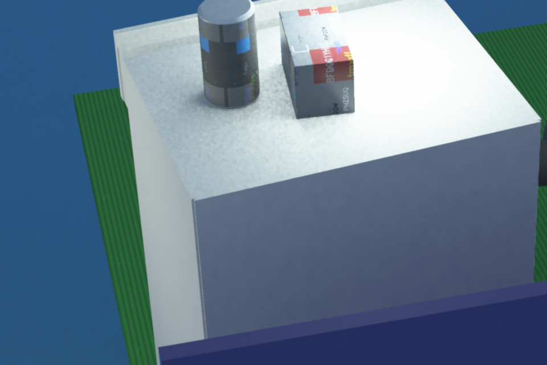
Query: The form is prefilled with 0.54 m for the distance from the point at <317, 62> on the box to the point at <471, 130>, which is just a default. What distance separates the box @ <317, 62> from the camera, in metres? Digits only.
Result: 2.04
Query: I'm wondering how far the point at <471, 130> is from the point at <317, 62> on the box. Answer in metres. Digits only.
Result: 0.19
